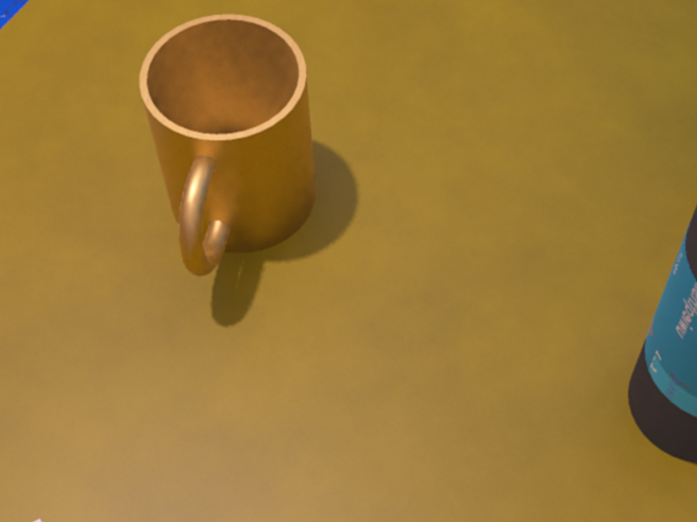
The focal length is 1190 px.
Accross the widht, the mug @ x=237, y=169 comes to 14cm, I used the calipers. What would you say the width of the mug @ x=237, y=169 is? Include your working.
Real size = 14.0 cm, as given
Answer: 14.0 cm
